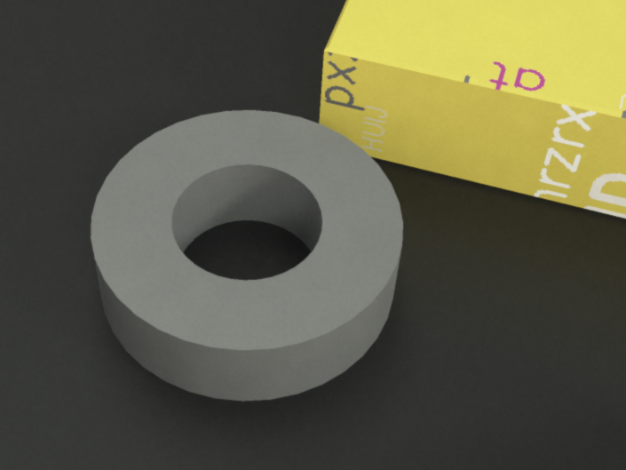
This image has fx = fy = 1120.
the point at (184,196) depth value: 242 millimetres
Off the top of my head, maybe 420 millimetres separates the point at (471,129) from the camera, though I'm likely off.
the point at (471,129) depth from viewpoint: 259 millimetres
